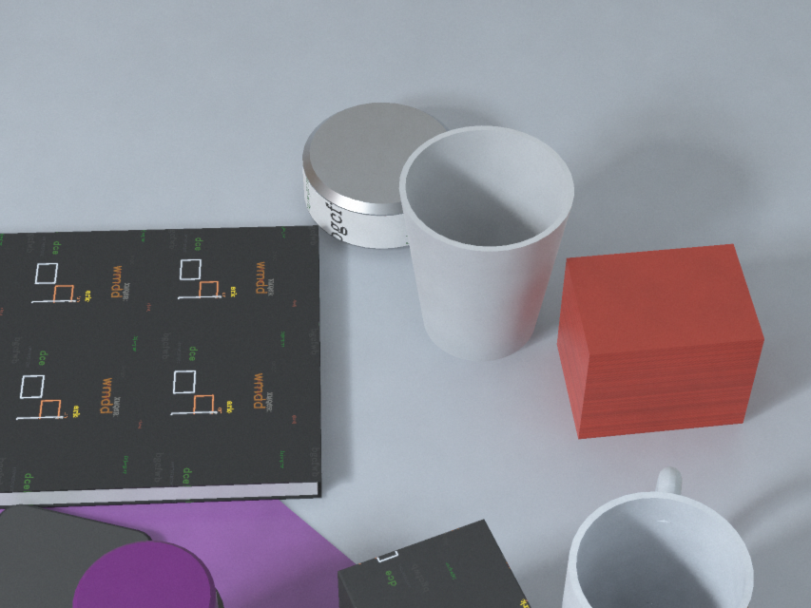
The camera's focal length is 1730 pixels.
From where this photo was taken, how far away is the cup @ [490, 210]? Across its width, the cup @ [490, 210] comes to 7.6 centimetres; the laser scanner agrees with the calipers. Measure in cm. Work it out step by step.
True span ~ 7.6 cm, as given
Edges: (404, 218), (553, 264)
Span in pixels = sqrt((553 - 404)**2 + (264 - 218)**2) = 156 px
Distance = focal length * true span / span in pixels = 1730 * 7.6 / 156 = 84.3 cm
